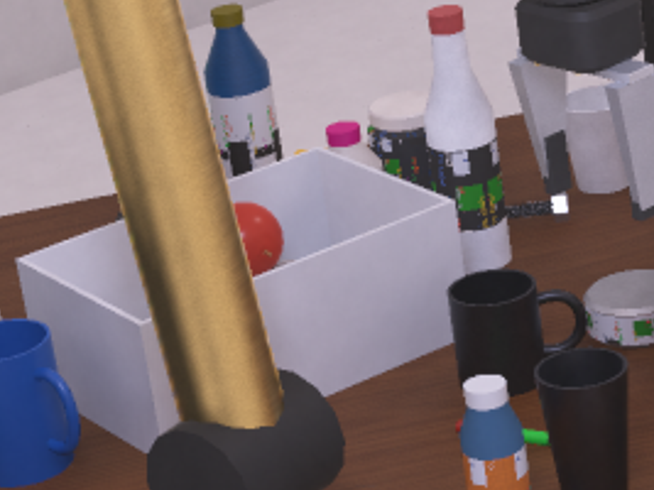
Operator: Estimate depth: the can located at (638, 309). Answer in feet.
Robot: 7.5 feet
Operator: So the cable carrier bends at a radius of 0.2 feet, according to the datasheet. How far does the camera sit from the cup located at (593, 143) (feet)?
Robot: 8.5 feet
